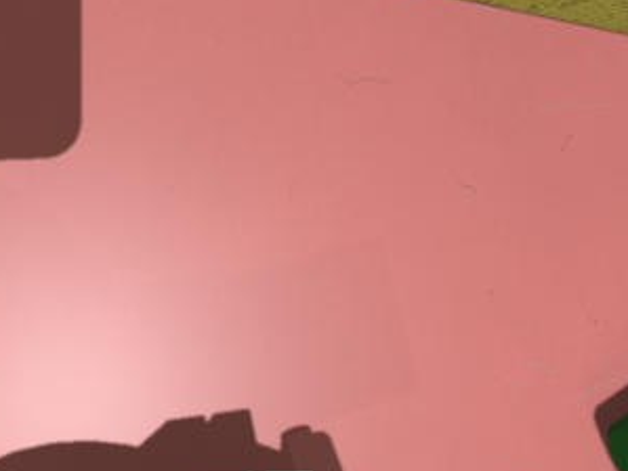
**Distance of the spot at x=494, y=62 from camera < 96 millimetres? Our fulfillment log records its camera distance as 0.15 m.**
No

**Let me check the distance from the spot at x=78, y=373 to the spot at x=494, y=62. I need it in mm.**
It comes to 87 millimetres.

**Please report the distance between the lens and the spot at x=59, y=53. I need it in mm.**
Depth: 123 millimetres.

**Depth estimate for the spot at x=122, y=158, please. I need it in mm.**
Depth: 126 millimetres.

